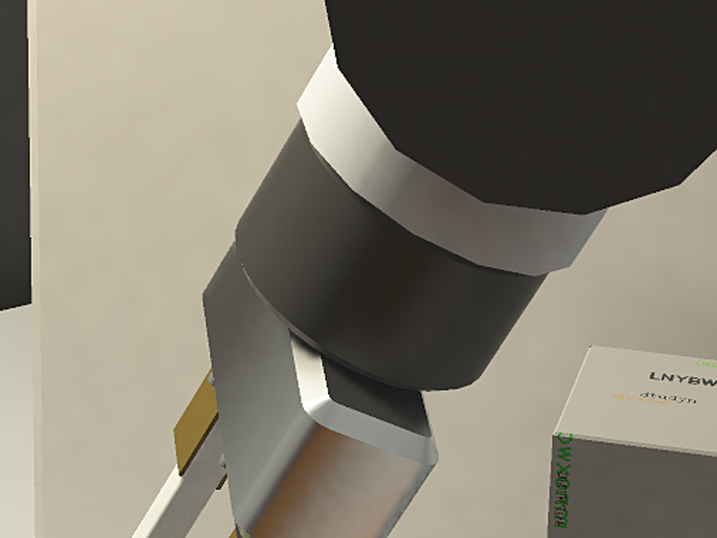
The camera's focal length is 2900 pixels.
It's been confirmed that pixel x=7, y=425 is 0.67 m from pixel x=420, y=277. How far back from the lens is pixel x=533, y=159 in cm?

72.5 centimetres

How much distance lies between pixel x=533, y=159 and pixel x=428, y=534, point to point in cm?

38.9 centimetres

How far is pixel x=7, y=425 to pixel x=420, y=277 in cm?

67 centimetres

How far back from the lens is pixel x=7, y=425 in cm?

140.8 centimetres

